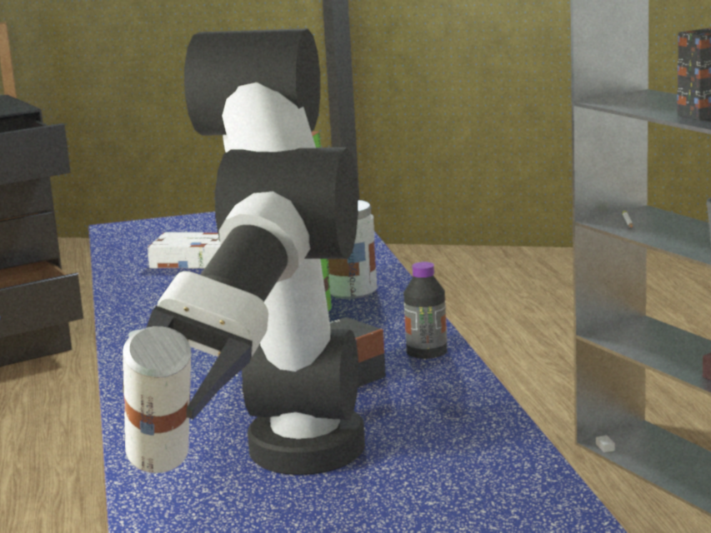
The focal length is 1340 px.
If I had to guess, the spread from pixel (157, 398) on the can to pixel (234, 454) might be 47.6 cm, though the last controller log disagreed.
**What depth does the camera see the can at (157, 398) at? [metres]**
The depth of the can at (157, 398) is 1.062 m.

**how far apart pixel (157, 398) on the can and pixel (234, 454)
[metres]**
Measured point to point, pixel (157, 398) on the can and pixel (234, 454) are 0.563 m apart.

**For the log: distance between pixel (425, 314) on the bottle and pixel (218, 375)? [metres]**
In the real scene, pixel (425, 314) on the bottle and pixel (218, 375) are separated by 0.761 m, point to point.

